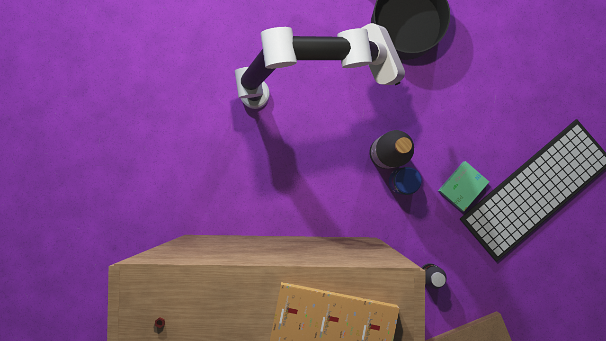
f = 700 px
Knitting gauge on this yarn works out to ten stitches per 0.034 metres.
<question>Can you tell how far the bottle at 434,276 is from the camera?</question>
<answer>1.523 metres</answer>
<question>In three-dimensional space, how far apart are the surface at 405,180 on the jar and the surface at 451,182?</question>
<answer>0.145 metres</answer>
